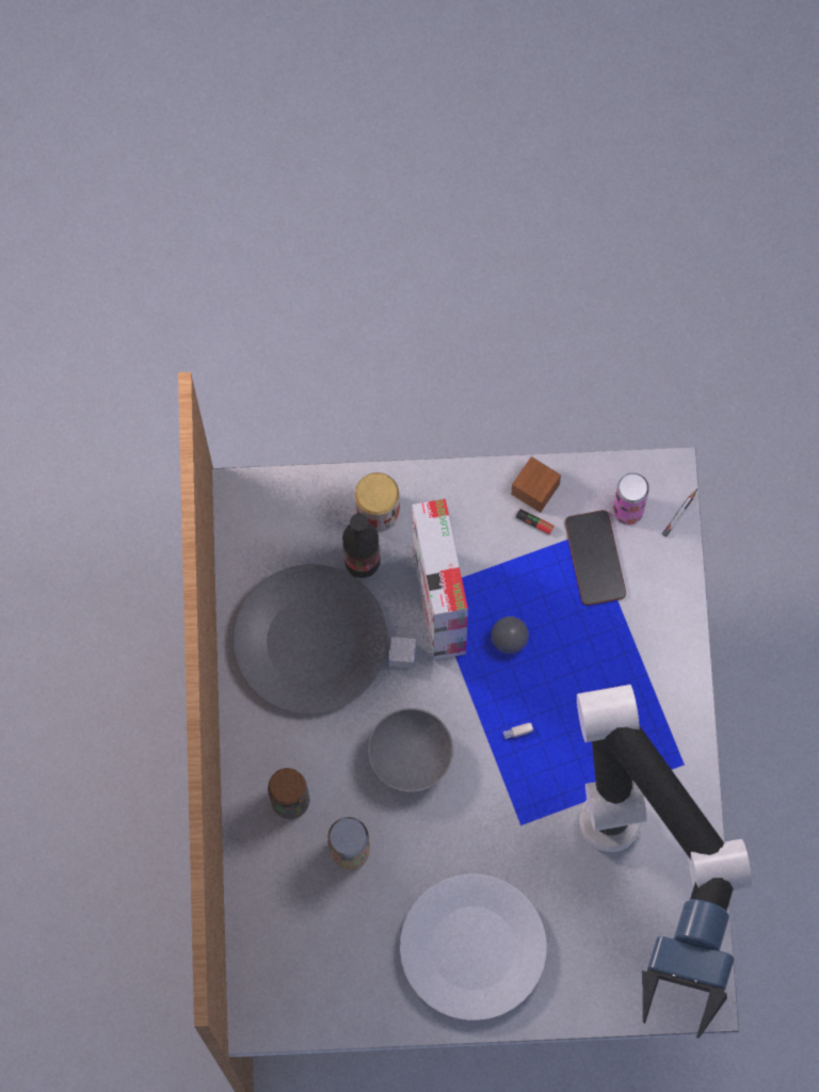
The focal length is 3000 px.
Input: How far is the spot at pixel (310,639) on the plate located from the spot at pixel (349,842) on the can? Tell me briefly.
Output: I'd say 1.3 feet.
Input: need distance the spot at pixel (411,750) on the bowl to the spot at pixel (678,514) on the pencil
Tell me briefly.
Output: I get 2 feet.
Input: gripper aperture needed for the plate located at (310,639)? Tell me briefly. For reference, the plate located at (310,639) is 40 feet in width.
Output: It looks closer to 0.8 feet, so I'd double-check that 40 feet.
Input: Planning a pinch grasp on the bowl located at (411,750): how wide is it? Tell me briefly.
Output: About 0.5 feet across.
